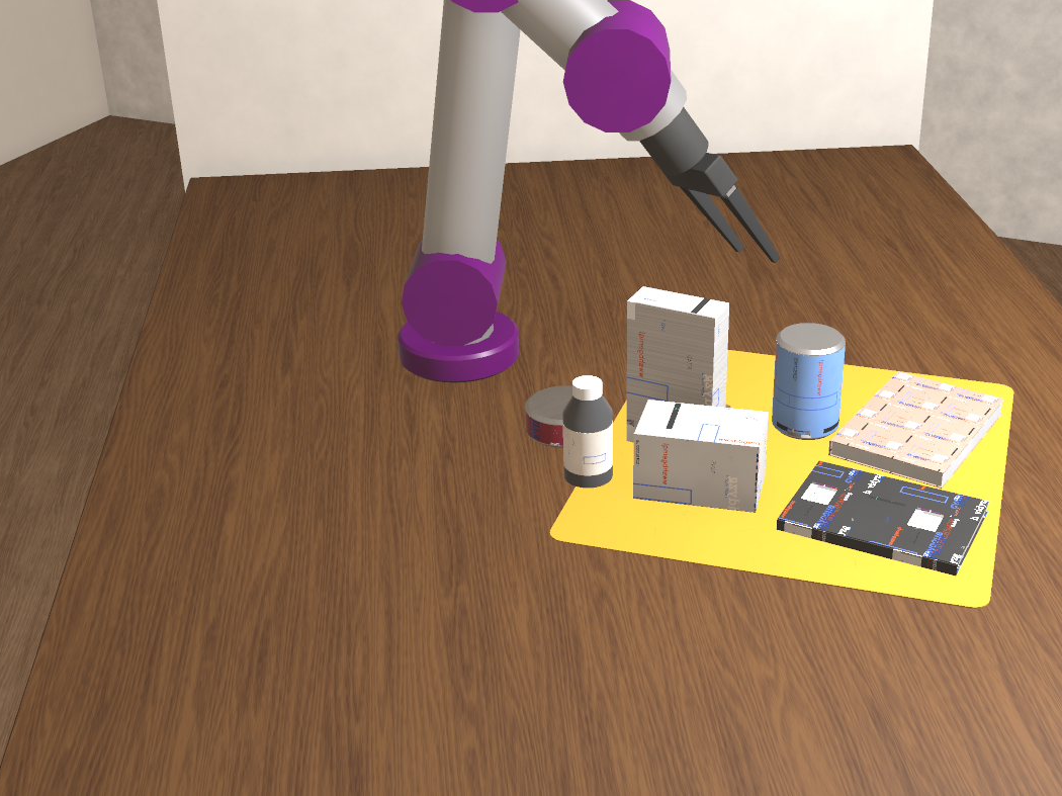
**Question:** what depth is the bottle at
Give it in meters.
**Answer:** 1.52 m.

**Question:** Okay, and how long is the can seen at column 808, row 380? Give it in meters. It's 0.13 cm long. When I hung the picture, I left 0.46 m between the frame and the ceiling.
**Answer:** About 0.13 m, going by the photo. Is 0.13 cm a typo?

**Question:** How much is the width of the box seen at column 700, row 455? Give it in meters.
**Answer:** 0.13 m.

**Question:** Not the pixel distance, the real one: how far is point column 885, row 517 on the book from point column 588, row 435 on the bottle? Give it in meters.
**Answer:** 0.31 m.

